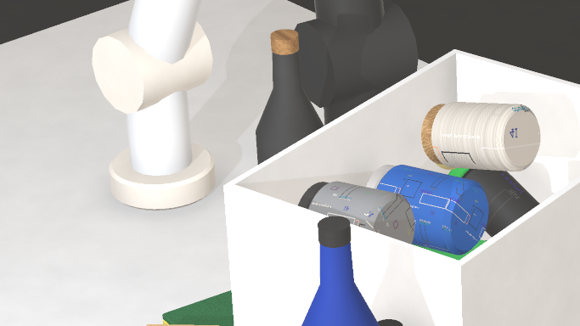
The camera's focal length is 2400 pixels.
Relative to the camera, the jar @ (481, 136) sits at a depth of 8.4 feet.
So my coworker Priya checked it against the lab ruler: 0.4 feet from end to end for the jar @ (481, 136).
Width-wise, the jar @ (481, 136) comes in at 0.2 feet.
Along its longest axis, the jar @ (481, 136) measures 0.4 feet.
